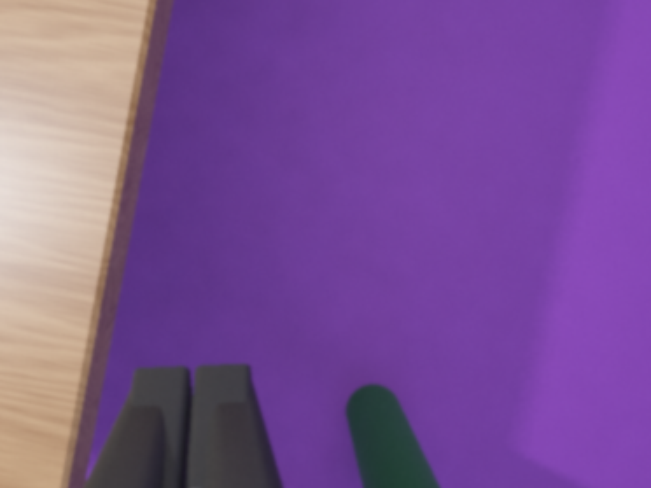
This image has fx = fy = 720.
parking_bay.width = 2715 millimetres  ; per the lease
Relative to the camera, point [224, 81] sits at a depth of 1133 millimetres.
